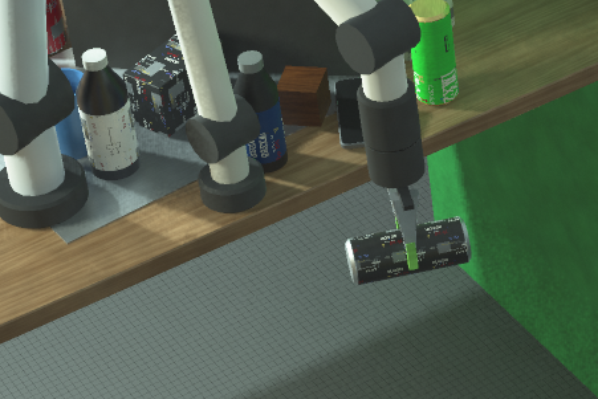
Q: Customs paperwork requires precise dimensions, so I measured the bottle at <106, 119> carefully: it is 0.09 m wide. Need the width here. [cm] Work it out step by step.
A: True size ≈ 9.0 cm (your figure)
No estimate is needed, so the answer is 9.0 cm.
